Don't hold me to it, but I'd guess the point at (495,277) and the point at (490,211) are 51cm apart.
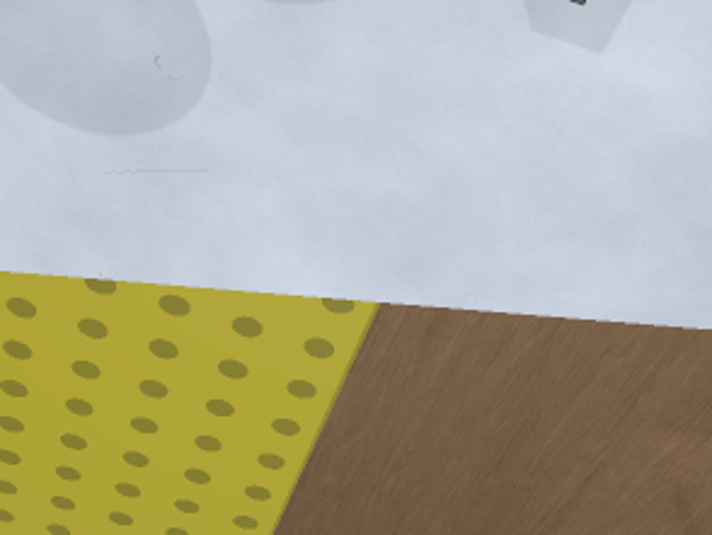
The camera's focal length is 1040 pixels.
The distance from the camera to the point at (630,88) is 27.3cm.
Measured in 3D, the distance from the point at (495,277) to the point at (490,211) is 2.9cm.
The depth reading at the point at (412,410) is 196.8cm.
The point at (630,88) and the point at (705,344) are 153.7cm apart.
